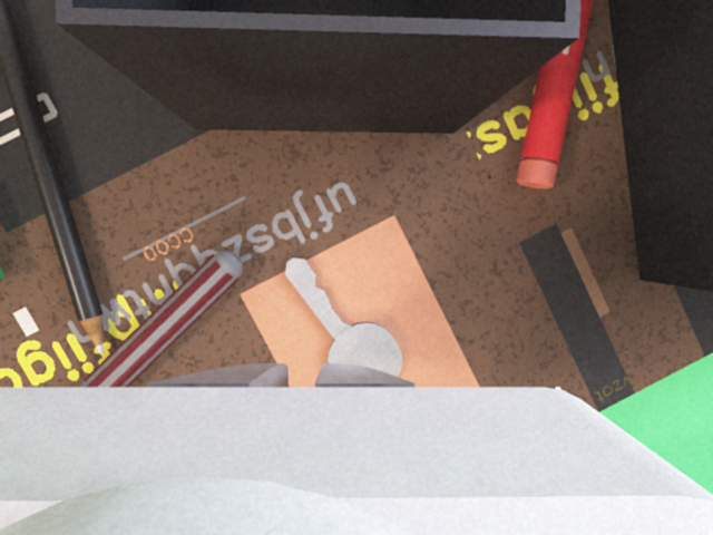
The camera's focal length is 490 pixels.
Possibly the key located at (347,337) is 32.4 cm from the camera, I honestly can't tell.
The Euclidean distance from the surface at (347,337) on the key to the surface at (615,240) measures 10.7 cm.
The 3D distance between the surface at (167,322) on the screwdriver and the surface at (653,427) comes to 18.7 cm.
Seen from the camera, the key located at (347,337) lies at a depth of 17.9 cm.
